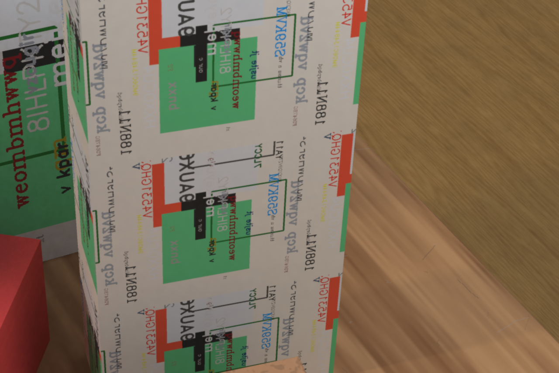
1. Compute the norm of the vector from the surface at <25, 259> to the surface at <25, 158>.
about 0.053 m
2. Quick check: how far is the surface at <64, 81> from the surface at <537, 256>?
about 1.547 m
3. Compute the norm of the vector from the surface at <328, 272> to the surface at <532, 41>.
about 2.023 m
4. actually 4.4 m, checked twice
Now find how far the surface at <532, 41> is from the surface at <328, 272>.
4.4 m
